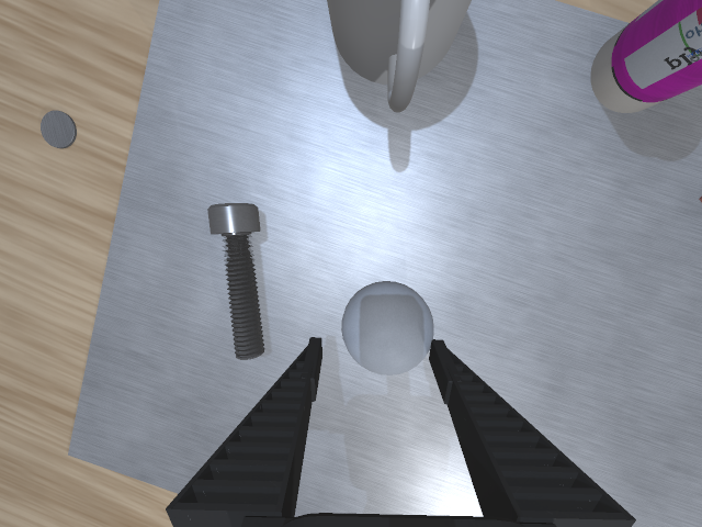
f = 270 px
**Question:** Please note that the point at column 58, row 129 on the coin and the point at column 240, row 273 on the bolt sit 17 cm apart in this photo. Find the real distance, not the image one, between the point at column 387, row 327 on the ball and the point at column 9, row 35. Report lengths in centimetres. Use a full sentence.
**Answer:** Taking depth into account, the point at column 387, row 327 on the ball and the point at column 9, row 35 are 32.3cm apart.

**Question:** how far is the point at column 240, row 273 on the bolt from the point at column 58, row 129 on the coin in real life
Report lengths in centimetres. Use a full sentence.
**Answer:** Measured in 3D, the distance from the point at column 58, row 129 on the coin to the point at column 240, row 273 on the bolt is 17cm.

